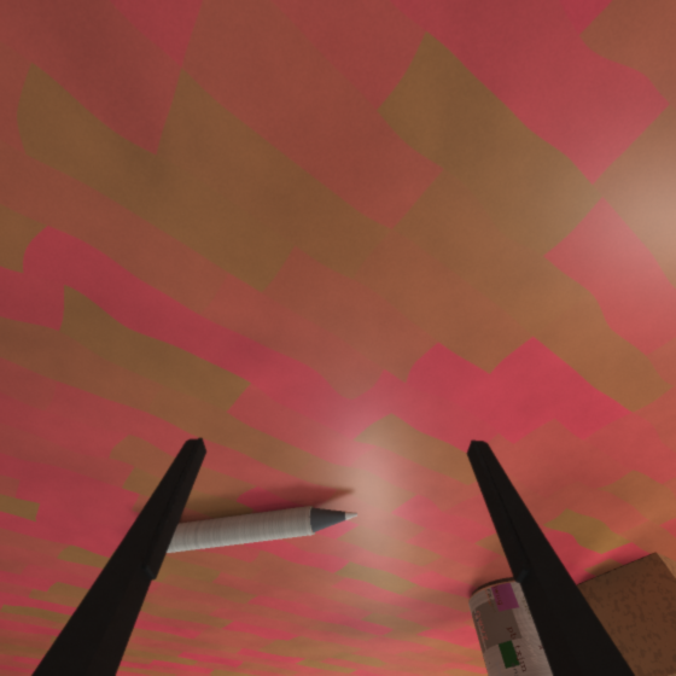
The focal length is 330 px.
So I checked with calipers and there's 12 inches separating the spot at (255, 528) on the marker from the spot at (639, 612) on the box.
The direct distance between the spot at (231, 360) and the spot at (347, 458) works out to 3.6 inches.
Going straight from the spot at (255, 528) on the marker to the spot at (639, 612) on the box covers 12 inches.
